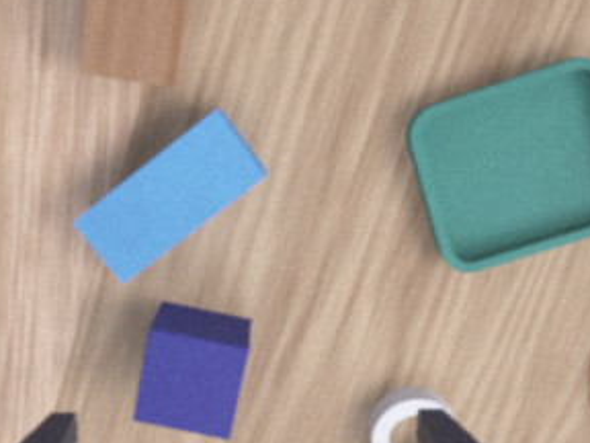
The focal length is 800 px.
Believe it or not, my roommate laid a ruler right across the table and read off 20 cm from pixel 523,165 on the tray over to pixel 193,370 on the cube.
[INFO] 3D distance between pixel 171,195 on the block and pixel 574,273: 22 cm
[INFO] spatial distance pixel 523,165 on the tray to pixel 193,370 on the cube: 20 cm
